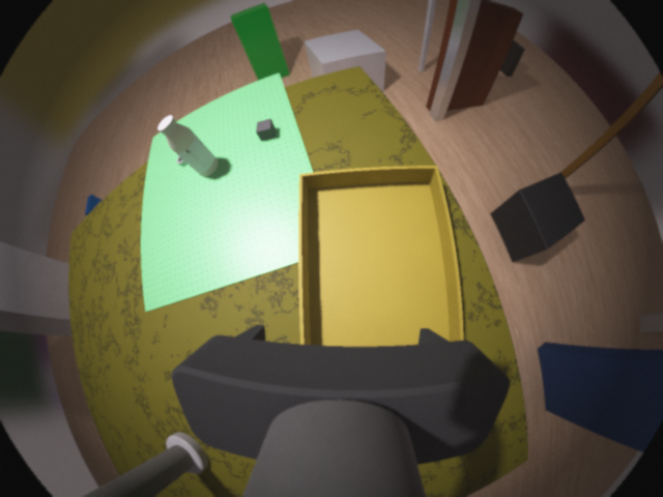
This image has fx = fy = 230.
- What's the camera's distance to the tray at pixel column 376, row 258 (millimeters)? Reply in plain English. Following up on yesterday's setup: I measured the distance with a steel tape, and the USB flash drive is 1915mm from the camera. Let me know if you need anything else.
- The distance from the camera to the tray at pixel column 376, row 258 is 309mm.
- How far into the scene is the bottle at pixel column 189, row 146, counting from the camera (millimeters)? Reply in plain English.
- The z-distance from the camera to the bottle at pixel column 189, row 146 is 305mm.
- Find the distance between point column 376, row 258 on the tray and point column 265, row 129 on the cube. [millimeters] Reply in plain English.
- Point column 376, row 258 on the tray and point column 265, row 129 on the cube are 288mm apart.
